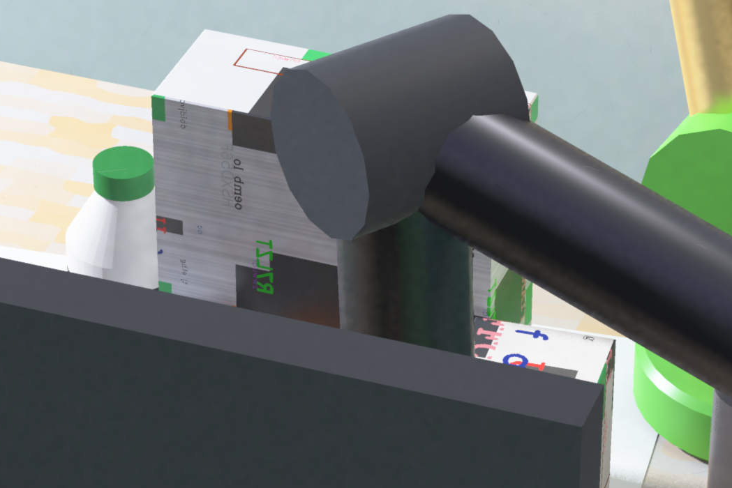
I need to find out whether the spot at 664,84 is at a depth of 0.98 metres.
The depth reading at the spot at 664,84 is 2.13 metres.
